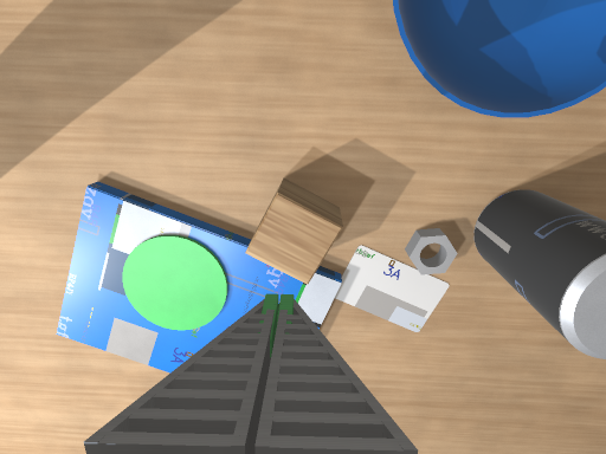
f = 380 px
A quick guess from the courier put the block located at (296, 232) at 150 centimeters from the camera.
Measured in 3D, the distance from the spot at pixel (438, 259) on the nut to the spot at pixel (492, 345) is 10.7 centimeters.
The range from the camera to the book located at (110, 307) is 32.3 centimeters.
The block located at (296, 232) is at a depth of 25.7 centimeters.
